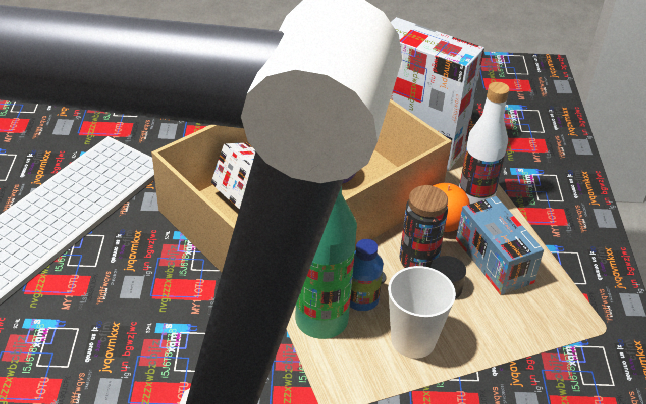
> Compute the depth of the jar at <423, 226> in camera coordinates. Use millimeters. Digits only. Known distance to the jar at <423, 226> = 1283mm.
1283
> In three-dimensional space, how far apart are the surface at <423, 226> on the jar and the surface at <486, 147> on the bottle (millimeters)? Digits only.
175
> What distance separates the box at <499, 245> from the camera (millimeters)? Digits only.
1302
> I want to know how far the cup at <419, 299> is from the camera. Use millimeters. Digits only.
1251
